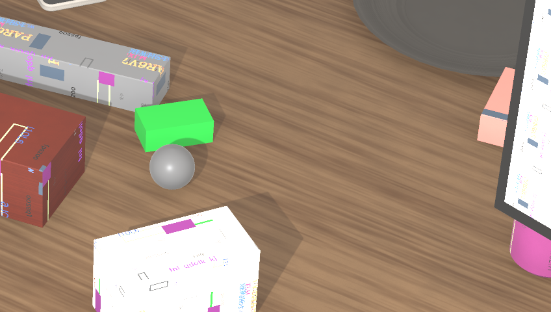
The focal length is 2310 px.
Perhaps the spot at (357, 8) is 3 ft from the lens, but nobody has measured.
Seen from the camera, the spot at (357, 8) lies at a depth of 7 ft.
